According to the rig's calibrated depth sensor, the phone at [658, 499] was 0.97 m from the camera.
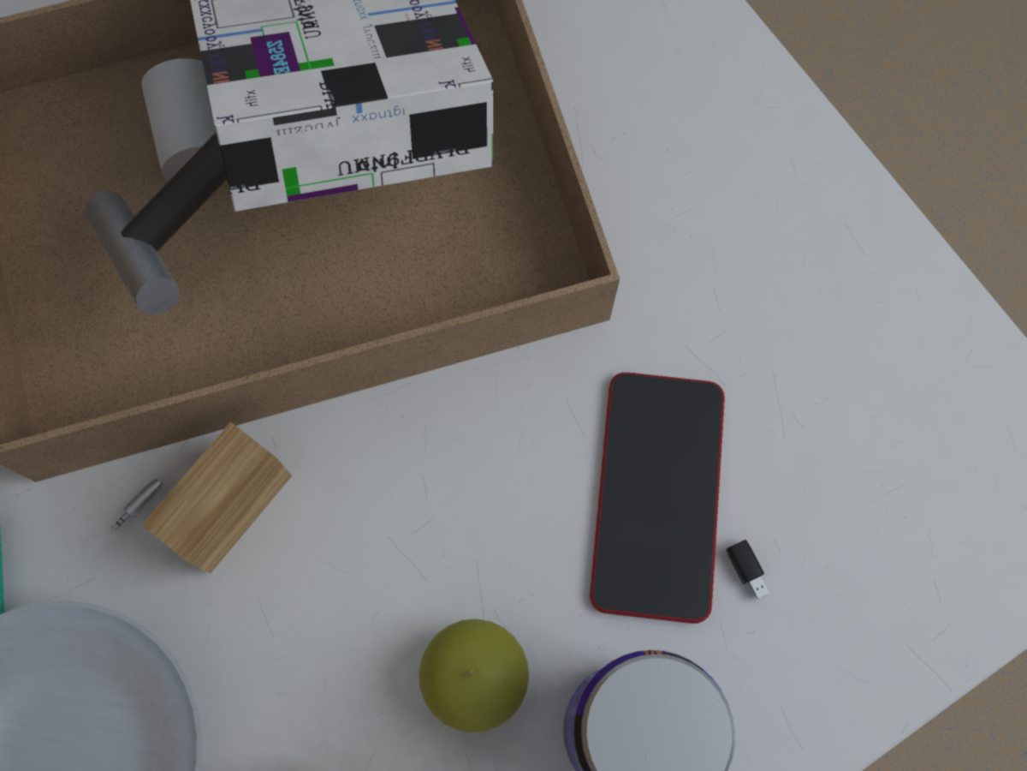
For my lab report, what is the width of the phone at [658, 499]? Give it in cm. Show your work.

Distance ~ 97.0 cm (given)
Opposite edges: (599, 492), (718, 503)
Apparent size = sqrt((718 - 599)**2 + (503 - 492)**2) = 120 px
Focal length ~ 1120 px
Actual size = distance * apparent size / focal length = 97.0 * 120 / 1120 = 10.4 cm
